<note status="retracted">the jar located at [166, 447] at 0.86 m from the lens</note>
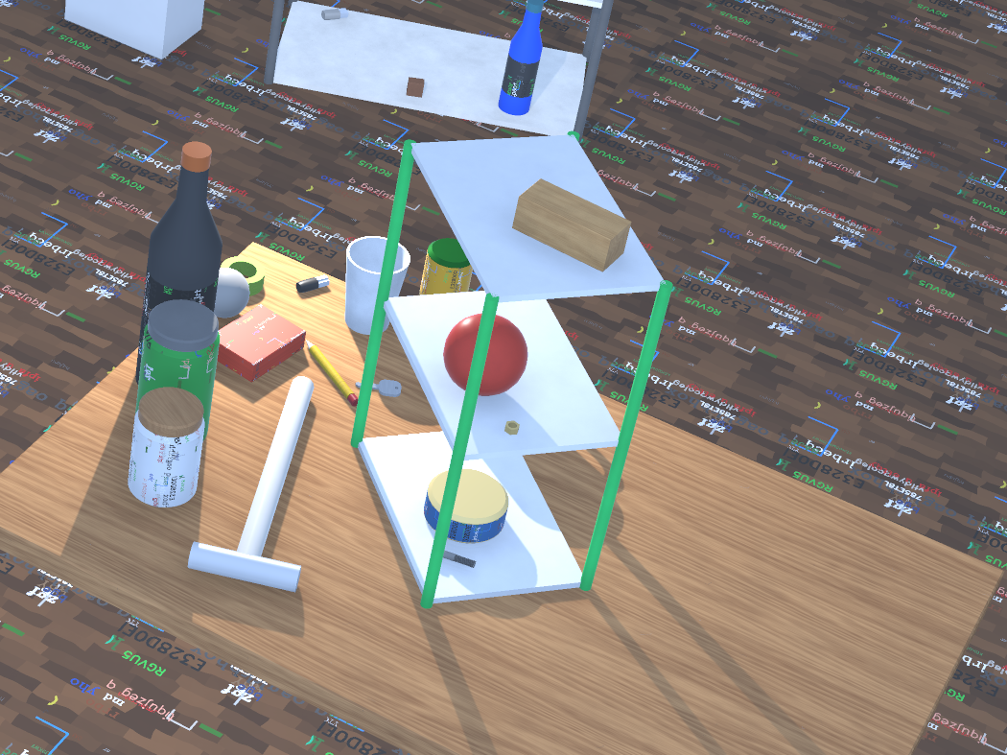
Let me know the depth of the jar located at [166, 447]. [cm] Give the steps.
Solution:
Real size ≈ 6.8 cm
Opposite edges: (132, 443), (200, 450)
Apparent size = sqrt((200 - 132)^2 + (450 - 443)^2) = 68 px
Focal length ≈ 2500 px
Depth = focal length * real size / apparent size = 2500 * 6.8 / 68 = 250.0 cm
